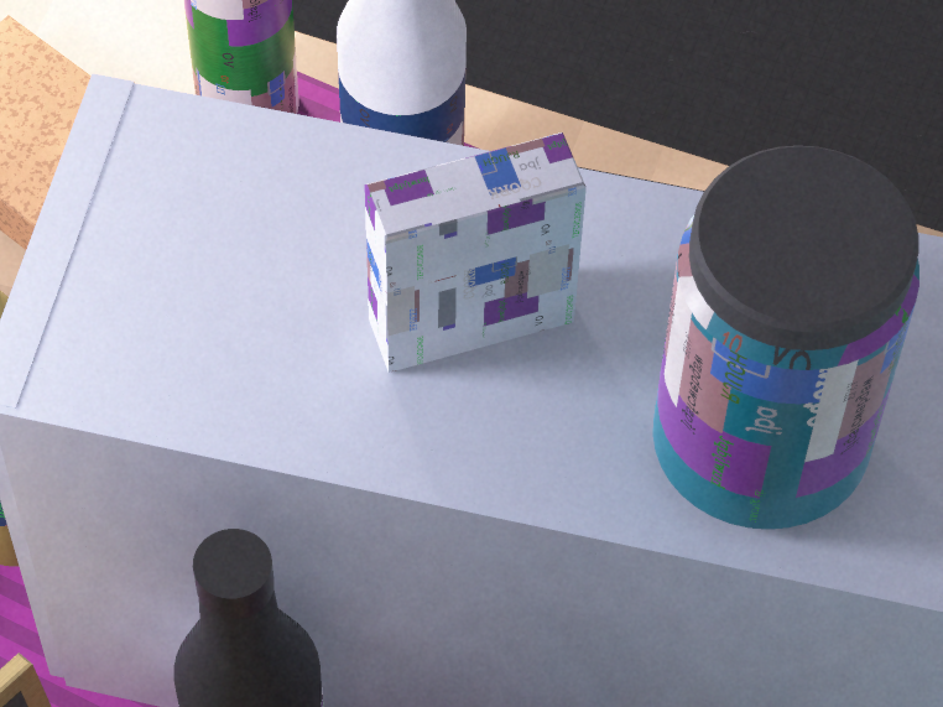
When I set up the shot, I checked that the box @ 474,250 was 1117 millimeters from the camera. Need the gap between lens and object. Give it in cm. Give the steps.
Distance from the camera = 111.7 cm (as stated)
No estimate is needed, so the answer is 111.7 cm.
